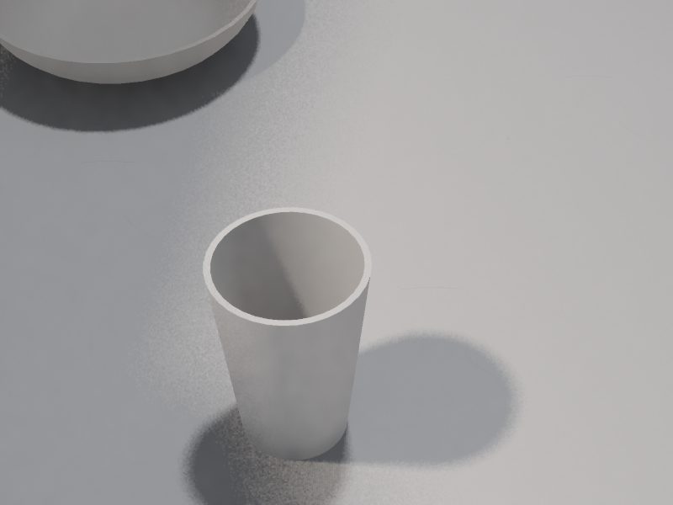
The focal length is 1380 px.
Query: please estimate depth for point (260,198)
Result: 0.772 meters
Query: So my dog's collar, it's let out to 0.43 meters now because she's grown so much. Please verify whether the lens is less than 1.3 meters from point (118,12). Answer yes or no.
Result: yes
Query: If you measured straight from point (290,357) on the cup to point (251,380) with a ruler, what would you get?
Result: 0.03 meters
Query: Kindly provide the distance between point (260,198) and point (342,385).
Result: 0.187 meters
